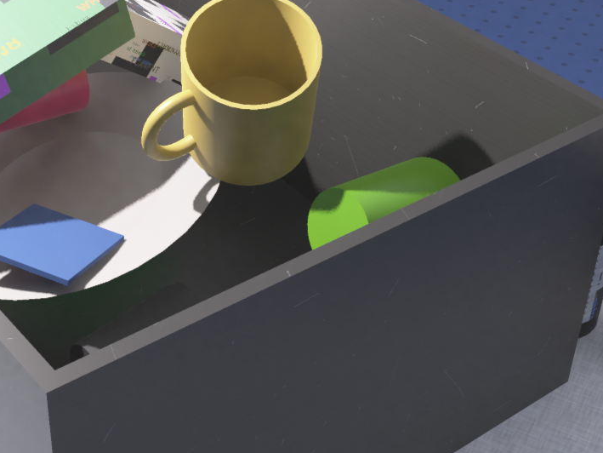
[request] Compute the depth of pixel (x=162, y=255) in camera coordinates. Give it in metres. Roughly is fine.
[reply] The depth is 0.96 m.
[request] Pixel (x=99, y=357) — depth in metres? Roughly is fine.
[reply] The depth is 0.55 m.
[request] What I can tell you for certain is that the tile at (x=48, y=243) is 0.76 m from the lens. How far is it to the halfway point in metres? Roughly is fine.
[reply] That would be 0.38 m.
